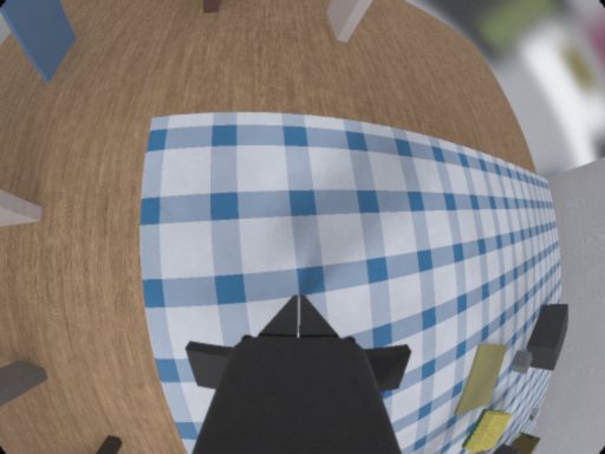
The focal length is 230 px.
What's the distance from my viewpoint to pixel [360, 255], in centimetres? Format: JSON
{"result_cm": 16.3}
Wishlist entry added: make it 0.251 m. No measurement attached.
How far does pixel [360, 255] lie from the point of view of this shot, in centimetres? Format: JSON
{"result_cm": 16.3}
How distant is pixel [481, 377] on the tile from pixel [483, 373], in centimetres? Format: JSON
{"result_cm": 0.7}
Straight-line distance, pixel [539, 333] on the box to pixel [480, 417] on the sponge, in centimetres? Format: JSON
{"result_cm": 19.7}
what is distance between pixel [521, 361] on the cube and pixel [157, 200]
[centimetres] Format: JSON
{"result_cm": 49}
